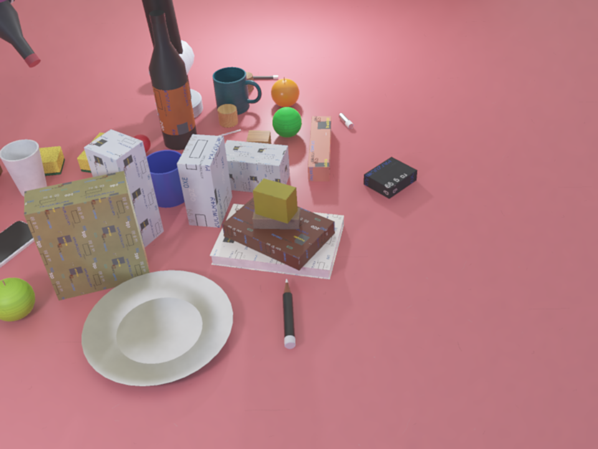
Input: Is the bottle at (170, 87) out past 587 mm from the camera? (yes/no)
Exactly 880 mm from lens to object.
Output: Yes
